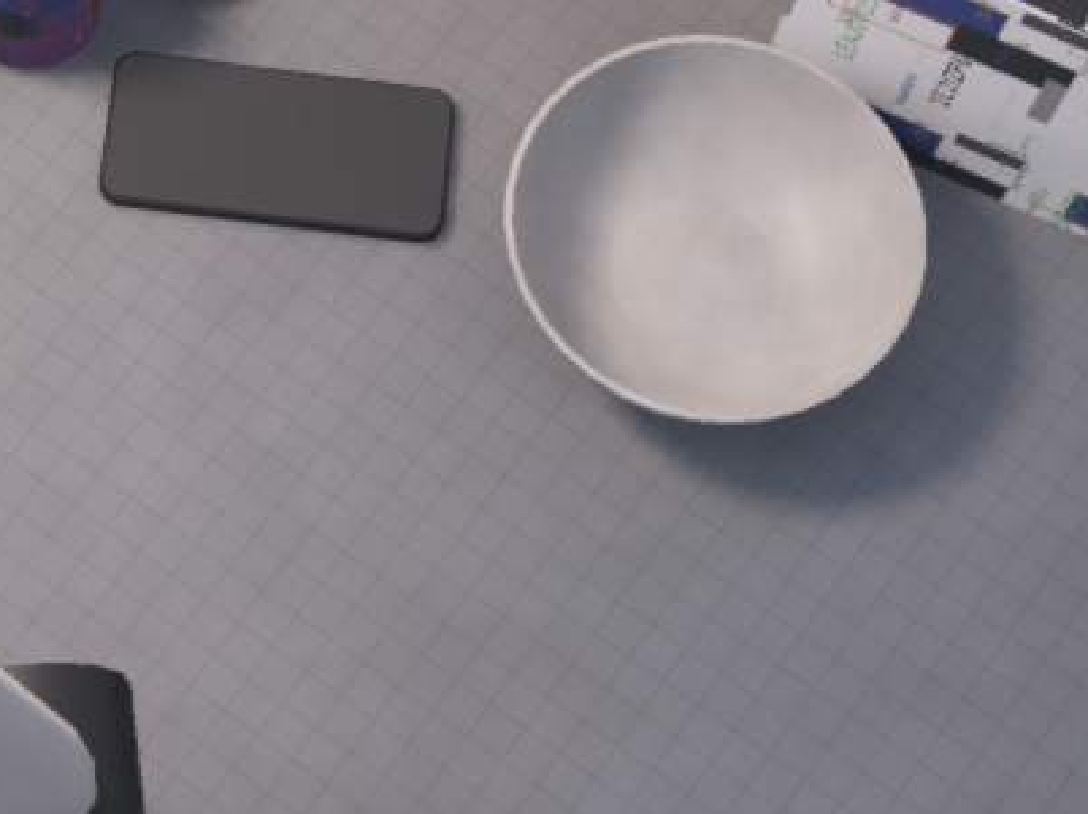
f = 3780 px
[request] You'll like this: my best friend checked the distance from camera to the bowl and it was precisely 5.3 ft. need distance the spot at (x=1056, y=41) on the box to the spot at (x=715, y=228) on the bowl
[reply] 0.6 ft
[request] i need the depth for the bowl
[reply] Using the given value, 5.3 ft.
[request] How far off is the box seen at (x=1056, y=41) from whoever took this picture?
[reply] 4.9 ft from the camera.
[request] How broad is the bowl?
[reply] 0.6 ft
